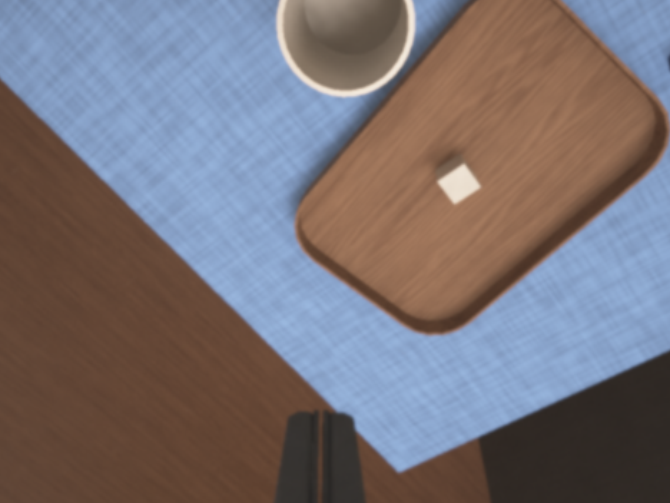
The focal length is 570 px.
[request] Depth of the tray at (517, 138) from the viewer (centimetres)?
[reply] approx. 43.4 cm
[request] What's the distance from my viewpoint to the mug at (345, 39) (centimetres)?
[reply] approx. 40.6 cm
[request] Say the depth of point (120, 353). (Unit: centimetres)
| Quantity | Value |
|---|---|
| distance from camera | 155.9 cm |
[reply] 155.9 cm
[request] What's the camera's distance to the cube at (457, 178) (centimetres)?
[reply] approx. 42.8 cm
